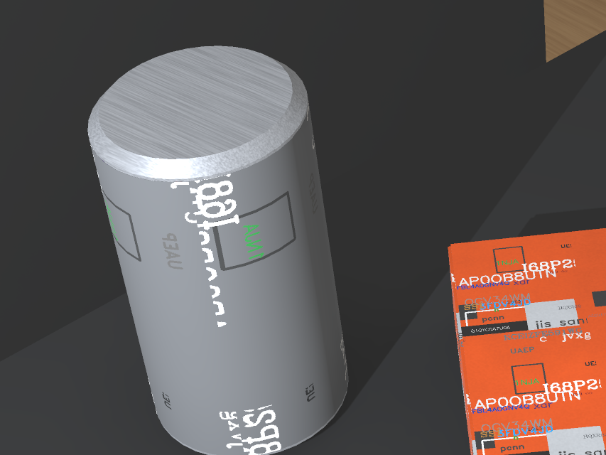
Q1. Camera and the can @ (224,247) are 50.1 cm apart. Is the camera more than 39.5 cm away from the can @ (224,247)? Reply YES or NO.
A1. YES

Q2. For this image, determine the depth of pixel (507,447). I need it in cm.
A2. 50.3 cm

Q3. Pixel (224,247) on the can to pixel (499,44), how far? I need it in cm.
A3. 72.5 cm

